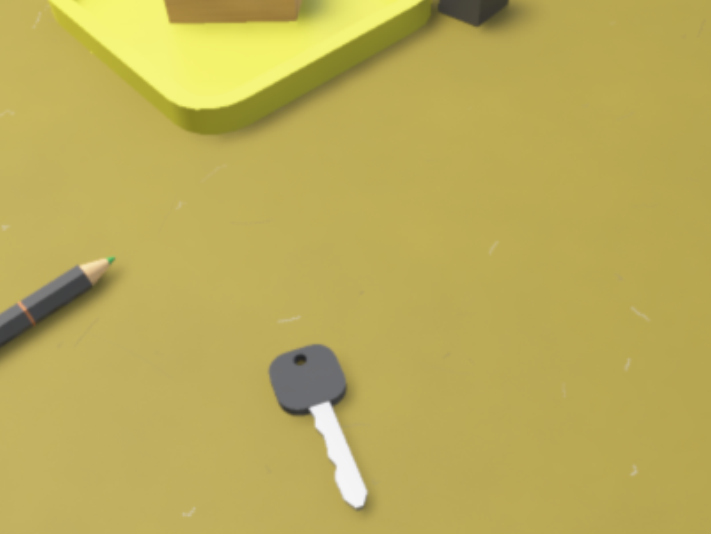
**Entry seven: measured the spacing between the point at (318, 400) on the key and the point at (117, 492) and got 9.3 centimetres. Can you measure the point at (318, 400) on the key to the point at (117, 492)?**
9.3 centimetres.

